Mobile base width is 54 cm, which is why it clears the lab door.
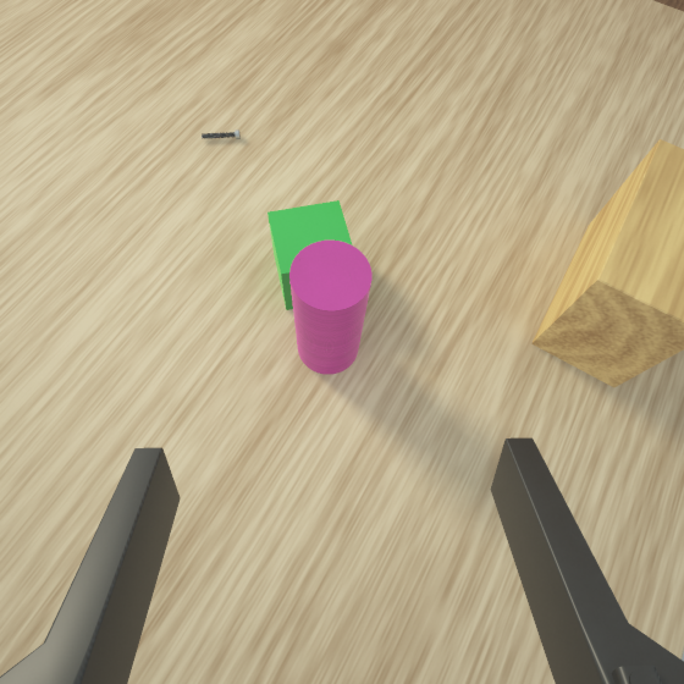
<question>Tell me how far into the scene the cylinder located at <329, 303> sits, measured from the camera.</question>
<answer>approximately 20.2 cm</answer>
